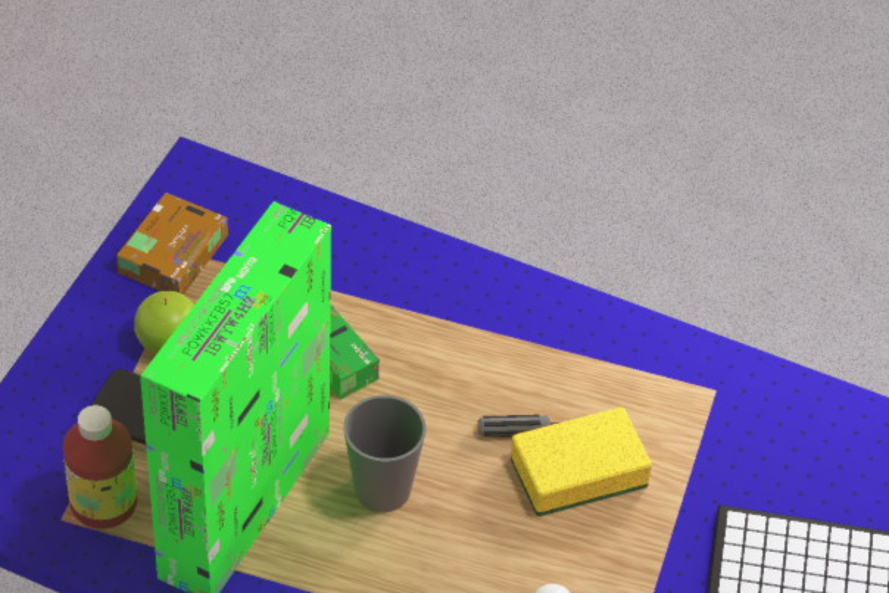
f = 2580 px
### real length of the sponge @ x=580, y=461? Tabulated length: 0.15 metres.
0.15 metres

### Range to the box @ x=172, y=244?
3.22 metres

